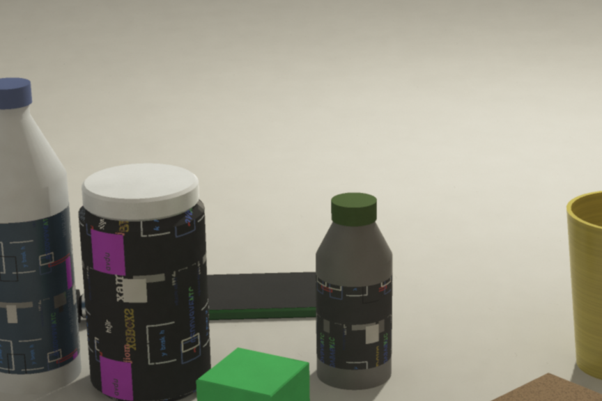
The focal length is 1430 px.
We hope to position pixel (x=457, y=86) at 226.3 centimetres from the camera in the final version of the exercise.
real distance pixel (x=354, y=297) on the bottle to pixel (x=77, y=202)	45.9 centimetres
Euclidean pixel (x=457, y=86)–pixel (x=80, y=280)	68.2 centimetres
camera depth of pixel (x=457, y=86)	168 centimetres
